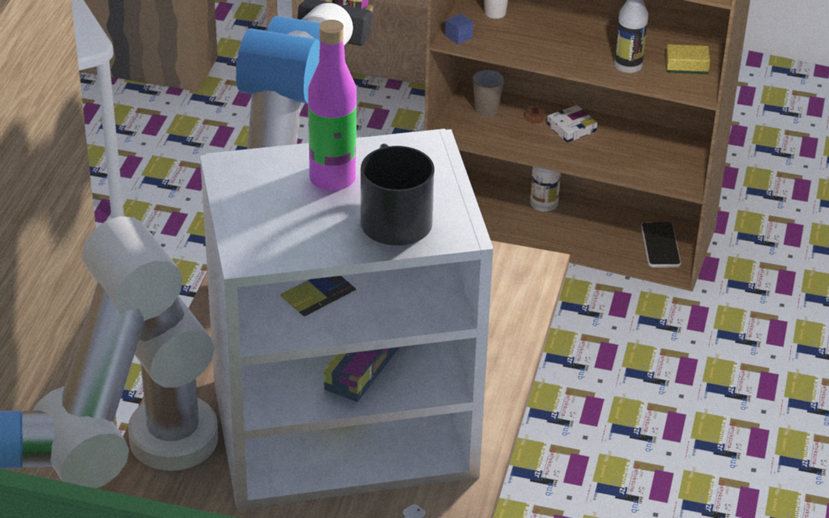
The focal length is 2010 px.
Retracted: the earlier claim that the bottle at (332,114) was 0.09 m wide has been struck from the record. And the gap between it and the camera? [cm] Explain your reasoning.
True size: about 5.9 cm
Edge pixels: (308, 104), (355, 104)
Size in the image = 355 - 308 = 47 px
Distance = focal length * true size / size in the image = 2010 * 5.9 / 47 = 252.3 cm
